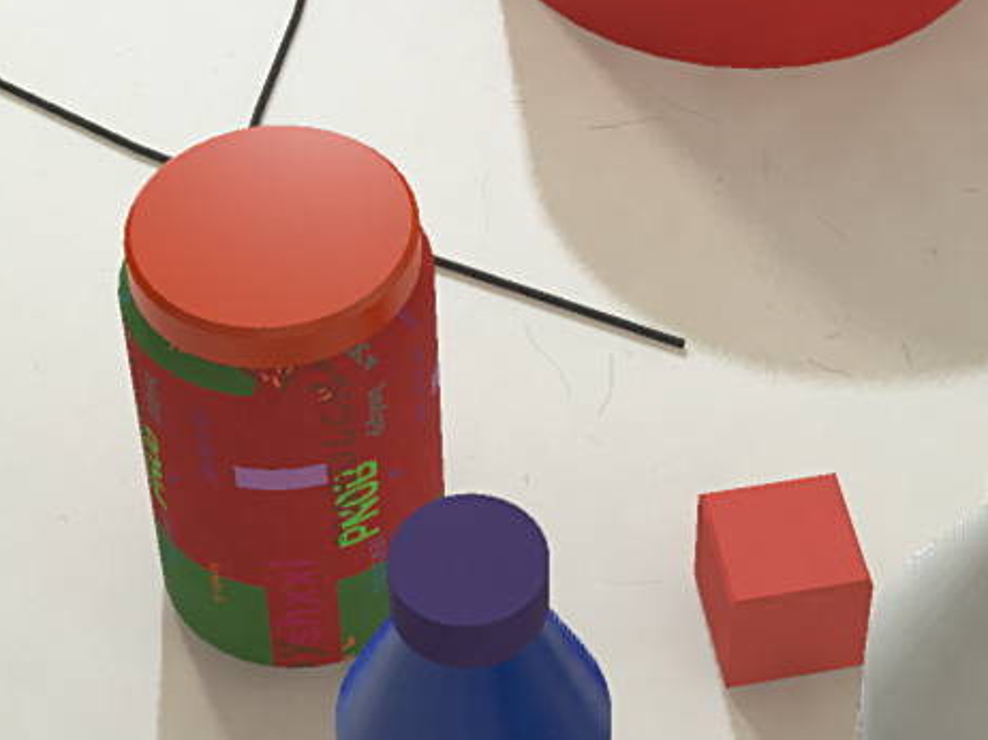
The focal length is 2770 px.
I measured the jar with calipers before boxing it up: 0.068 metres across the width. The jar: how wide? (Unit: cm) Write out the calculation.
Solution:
True span ≈ 6.8 cm (your figure)
No estimate is needed, so the answer is 6.8 cm.
